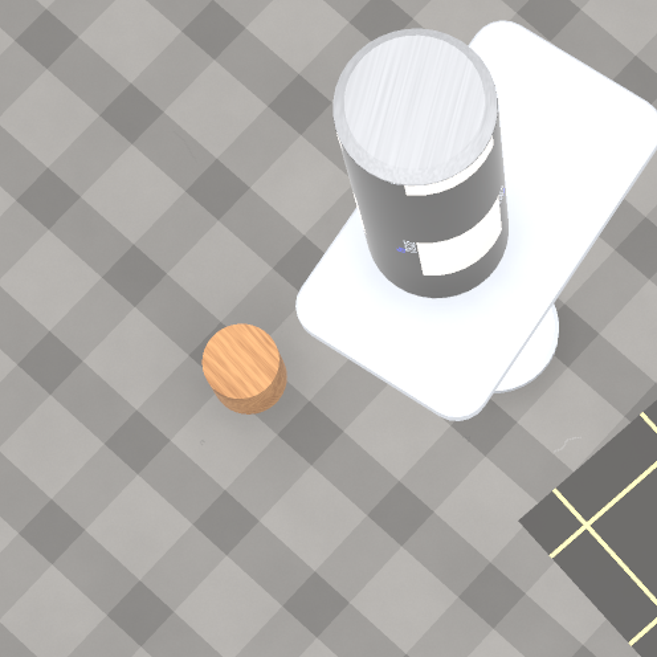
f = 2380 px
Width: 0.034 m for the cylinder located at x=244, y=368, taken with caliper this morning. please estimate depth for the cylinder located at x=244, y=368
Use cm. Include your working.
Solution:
True size ≈ 3.4 cm, as given
Edges: (211, 386), (278, 352)
Apparent size = √((278 - 211)² + (386 - 352)²) = 75 px
Depth = focal length · true size / apparent size = 2380 · 3.4 / 75 = 107.9 cm
